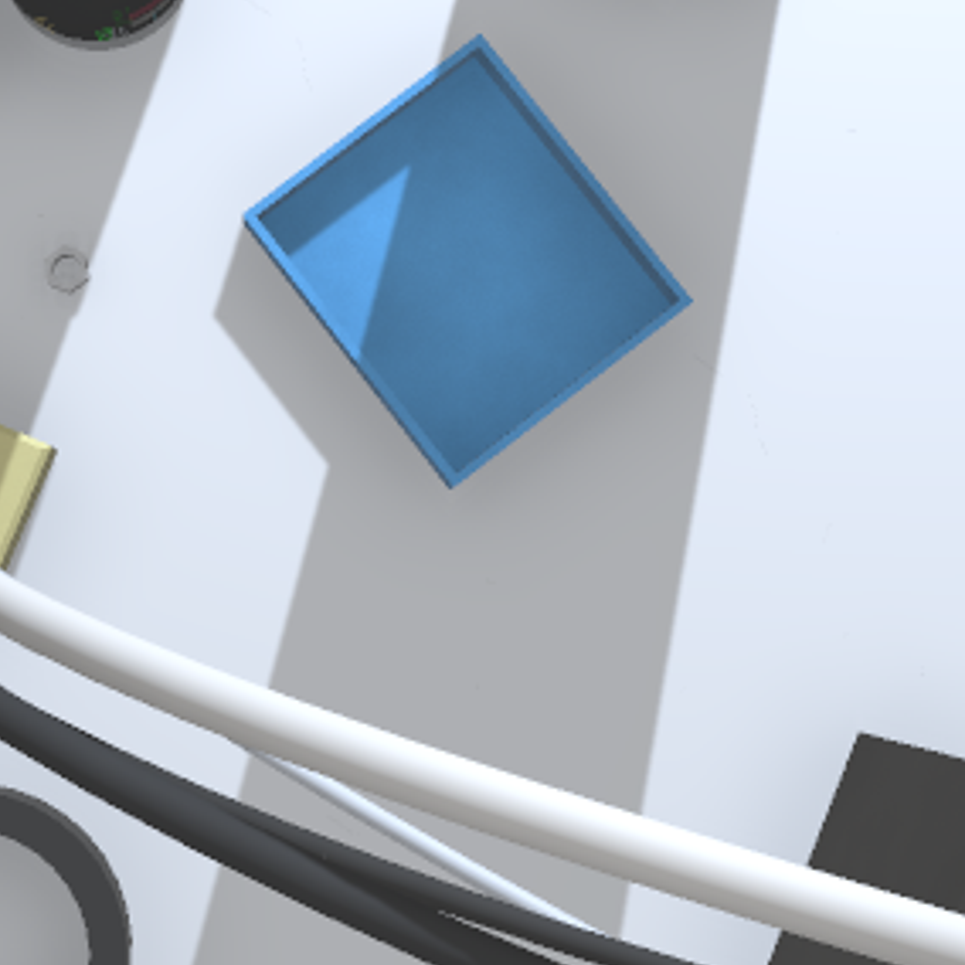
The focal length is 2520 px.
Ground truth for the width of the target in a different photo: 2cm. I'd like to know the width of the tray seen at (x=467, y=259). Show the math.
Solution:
Depth ≈ 77.5 cm
Opposite edges: (347, 352), (585, 166)
Size in the image = √((585 - 347)² + (352 - 166)²) = 302 px
True size = depth × size in the image / focal length = 77.5 × 302 / 2520 = 9.3 cm
